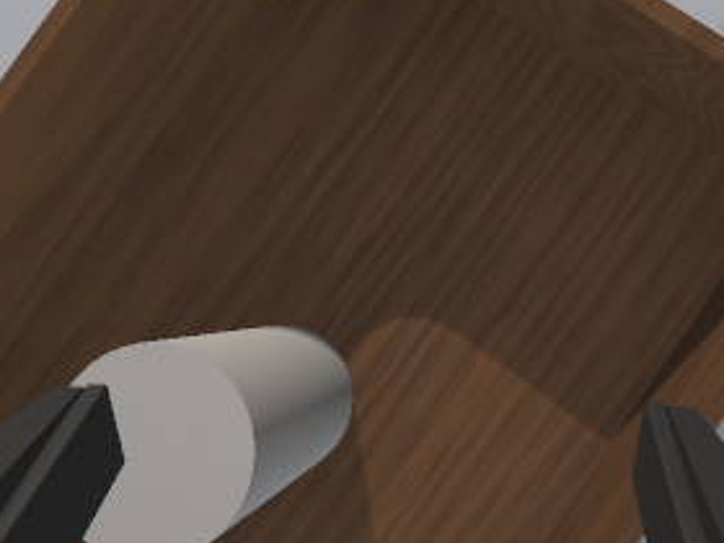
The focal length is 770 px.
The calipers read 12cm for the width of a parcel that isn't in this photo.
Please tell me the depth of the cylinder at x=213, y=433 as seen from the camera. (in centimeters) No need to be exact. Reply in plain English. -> 13cm or so.
